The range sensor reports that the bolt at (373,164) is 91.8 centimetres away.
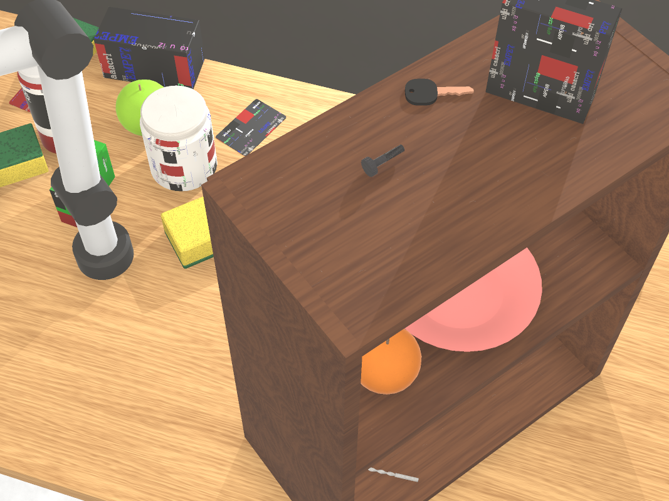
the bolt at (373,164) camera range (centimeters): 91.8
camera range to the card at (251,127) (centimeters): 169.9
